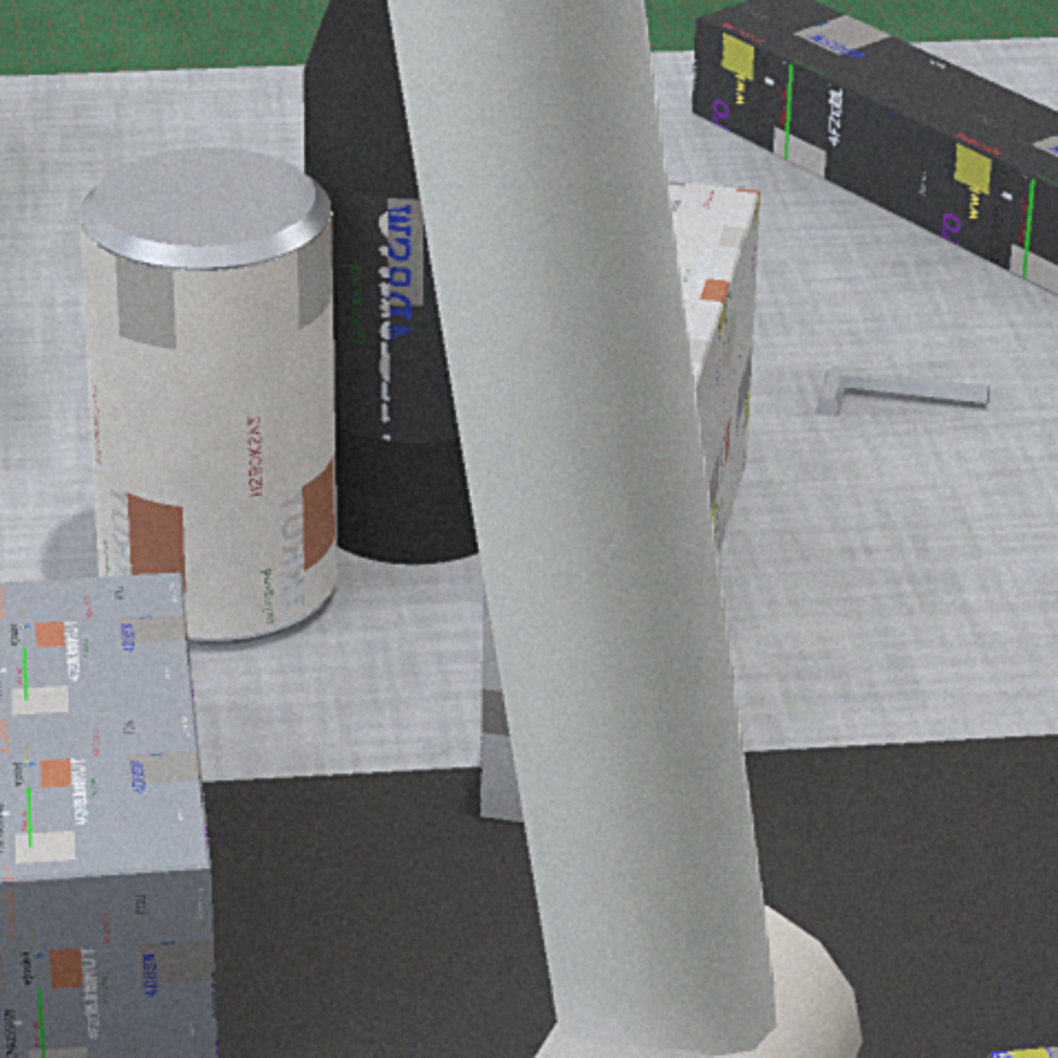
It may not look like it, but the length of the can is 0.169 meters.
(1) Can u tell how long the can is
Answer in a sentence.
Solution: No need to estimate: it's 0.169 meters.
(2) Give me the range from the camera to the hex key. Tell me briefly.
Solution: Depth: 1.437 meters.
